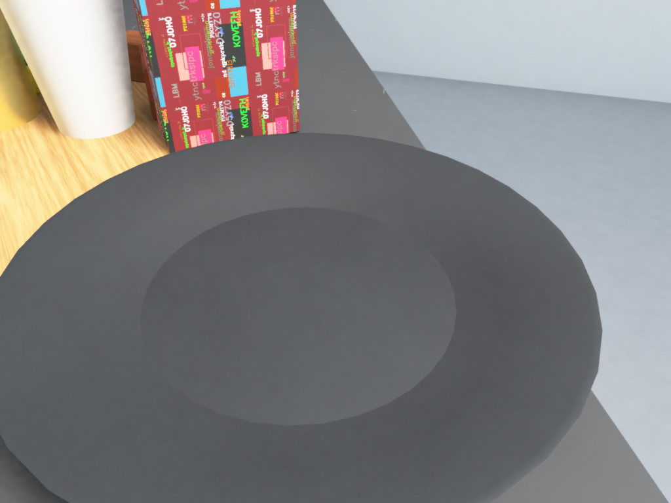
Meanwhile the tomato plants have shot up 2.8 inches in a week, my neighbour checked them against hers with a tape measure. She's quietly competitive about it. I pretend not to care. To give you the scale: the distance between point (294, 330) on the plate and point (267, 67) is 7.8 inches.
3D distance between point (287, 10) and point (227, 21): 1.5 inches
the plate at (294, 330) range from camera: 8.5 inches
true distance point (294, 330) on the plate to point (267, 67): 7.8 inches
